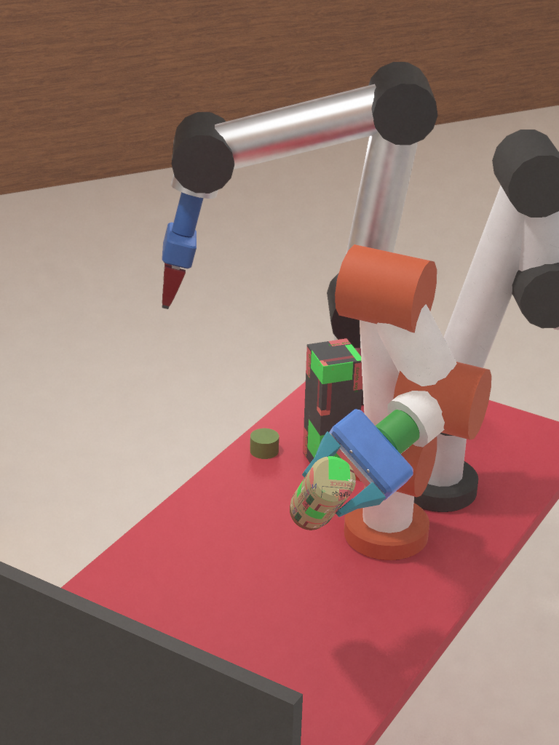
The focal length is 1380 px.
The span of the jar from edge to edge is 0.06 m.
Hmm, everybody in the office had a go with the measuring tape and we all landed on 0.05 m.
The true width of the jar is 0.05 m.
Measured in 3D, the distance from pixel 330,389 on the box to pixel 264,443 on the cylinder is 0.15 m.
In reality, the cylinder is 0.04 m wide.
